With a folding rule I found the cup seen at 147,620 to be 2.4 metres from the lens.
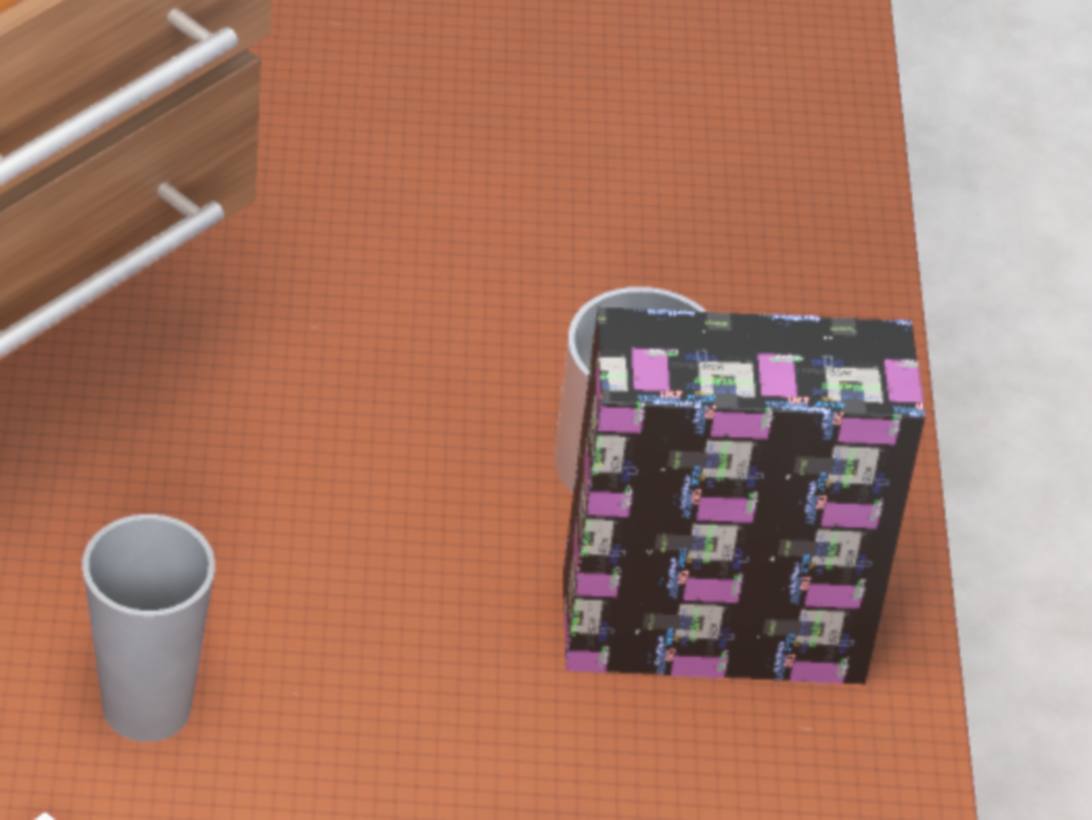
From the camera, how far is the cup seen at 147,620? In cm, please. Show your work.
Depth = 240.0 cm (from the question)
No estimate is needed, so the answer is 240.0 cm.
